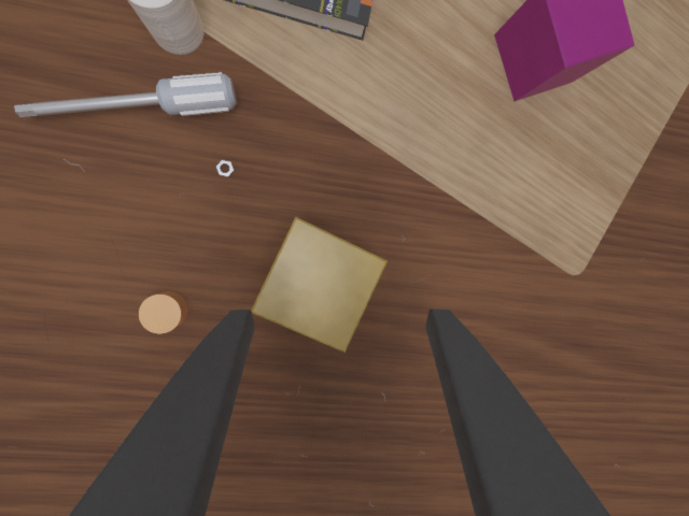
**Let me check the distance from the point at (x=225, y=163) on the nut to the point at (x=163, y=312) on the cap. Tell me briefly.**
It comes to 10.5 cm.

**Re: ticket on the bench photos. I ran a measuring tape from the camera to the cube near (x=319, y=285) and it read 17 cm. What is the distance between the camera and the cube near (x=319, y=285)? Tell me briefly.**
17 cm, going by the figure you gave.

